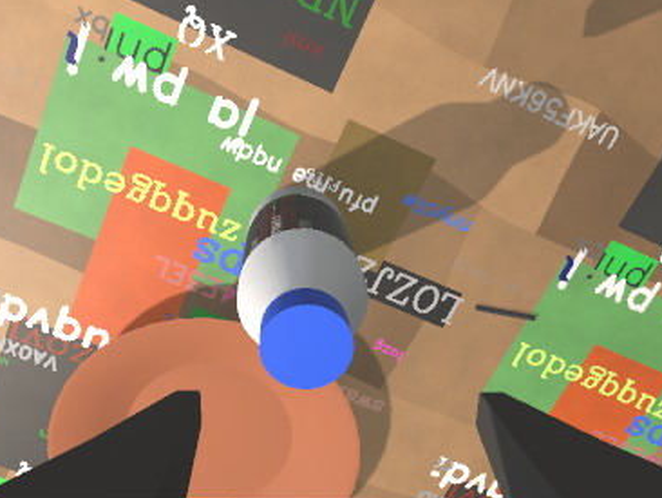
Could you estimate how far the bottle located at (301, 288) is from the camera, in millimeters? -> 192 mm
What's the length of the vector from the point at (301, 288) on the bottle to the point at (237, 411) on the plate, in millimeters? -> 157 mm
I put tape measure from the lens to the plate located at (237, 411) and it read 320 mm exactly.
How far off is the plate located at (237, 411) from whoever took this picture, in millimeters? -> 320 mm
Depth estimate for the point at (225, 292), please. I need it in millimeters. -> 301 mm
